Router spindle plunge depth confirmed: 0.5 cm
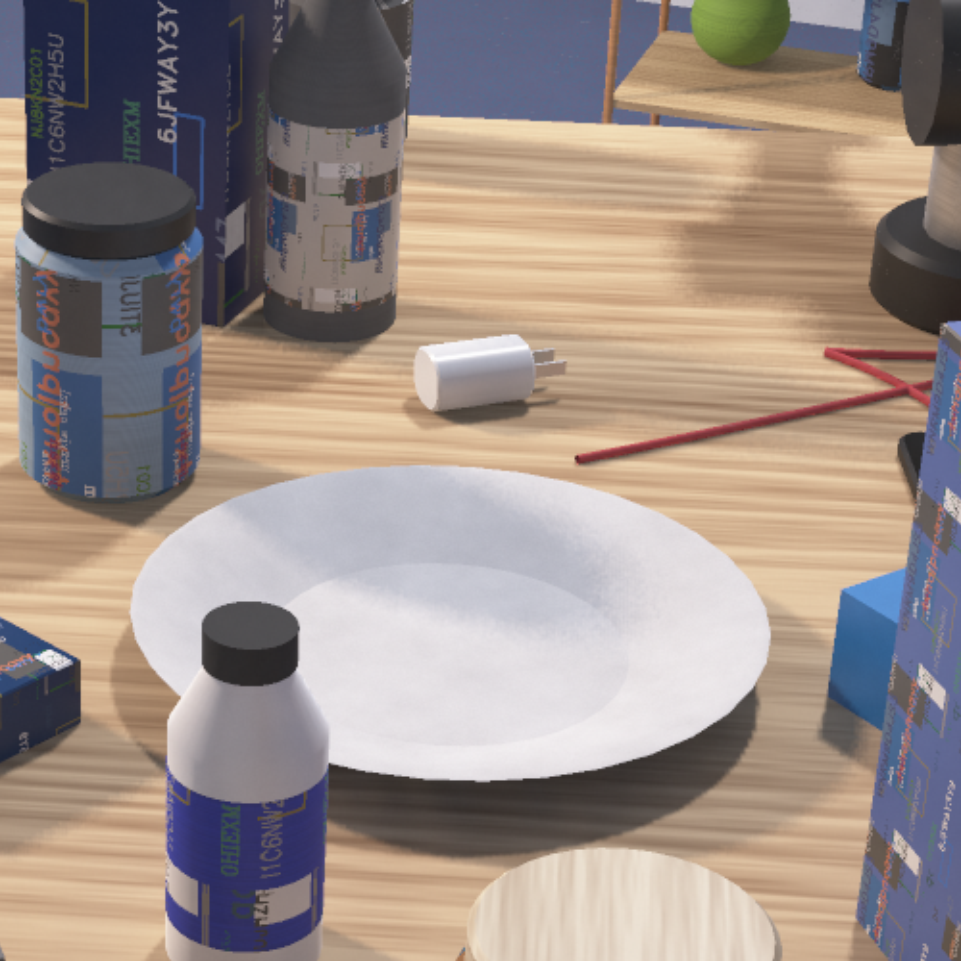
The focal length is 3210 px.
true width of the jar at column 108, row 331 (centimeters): 7.3
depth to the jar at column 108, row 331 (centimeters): 126.7
